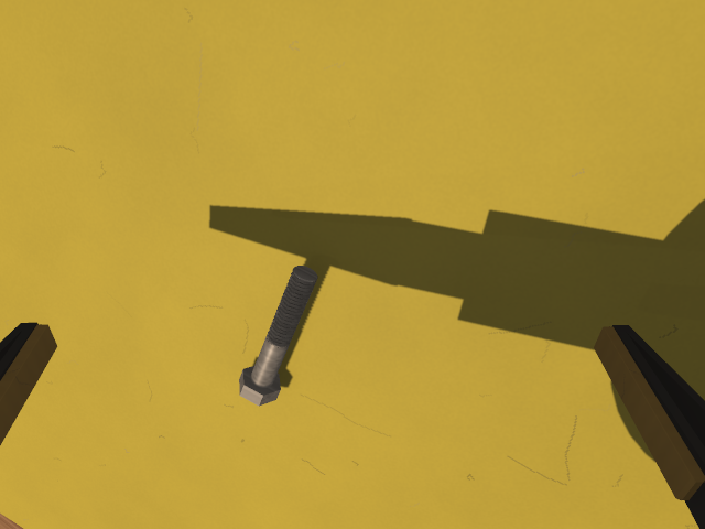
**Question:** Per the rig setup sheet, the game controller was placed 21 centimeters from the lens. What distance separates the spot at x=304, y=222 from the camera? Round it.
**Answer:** The depth is 11 centimeters.

